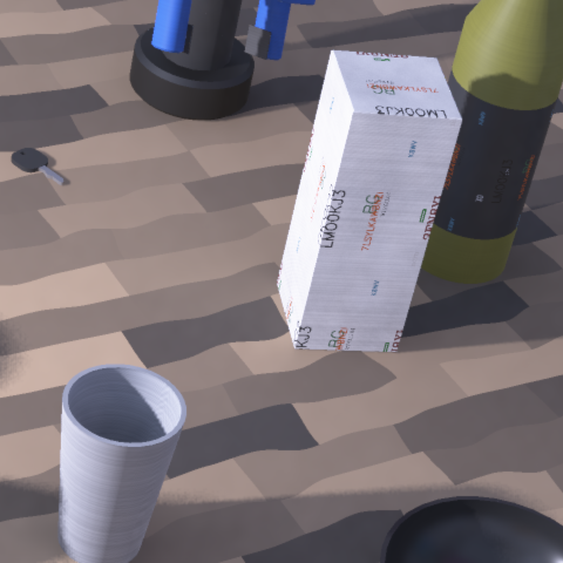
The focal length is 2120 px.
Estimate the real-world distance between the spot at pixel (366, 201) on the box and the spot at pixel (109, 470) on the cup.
28.1 cm.
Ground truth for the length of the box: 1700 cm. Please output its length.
It looks closer to 20.4 cm, so I'd double-check that 1700 cm.
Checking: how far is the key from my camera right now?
151.7 cm.
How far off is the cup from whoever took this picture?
116.4 cm.
